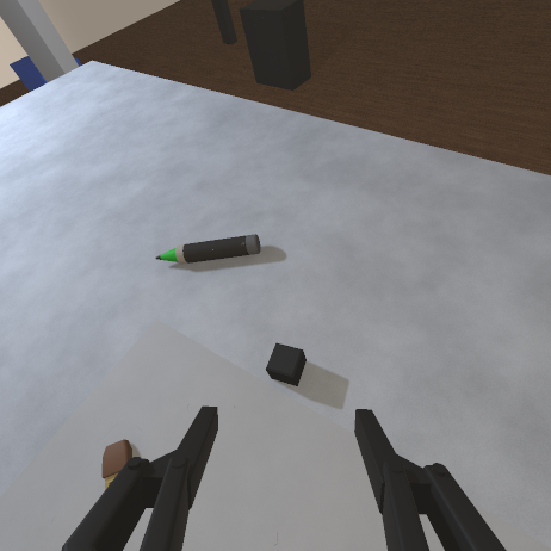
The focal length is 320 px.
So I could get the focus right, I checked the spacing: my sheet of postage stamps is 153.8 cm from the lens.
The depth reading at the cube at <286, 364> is 21.3 cm.
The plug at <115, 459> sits 21 cm from the camera.
